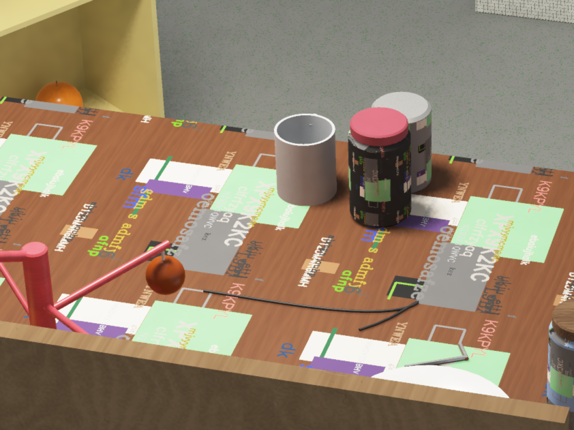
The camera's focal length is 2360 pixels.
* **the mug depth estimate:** 2.88 m
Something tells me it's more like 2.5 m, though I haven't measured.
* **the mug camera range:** 2.88 m
